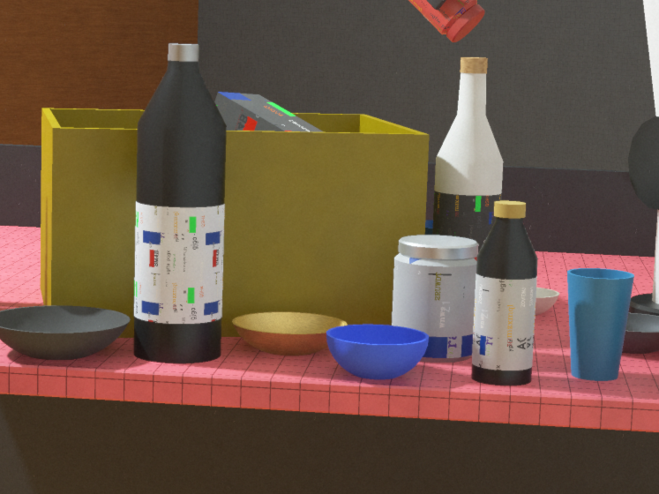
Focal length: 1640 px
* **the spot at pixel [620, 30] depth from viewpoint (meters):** 5.31
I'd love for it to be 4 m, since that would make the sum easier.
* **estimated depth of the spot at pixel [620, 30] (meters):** 5.31
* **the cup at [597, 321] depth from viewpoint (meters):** 1.58
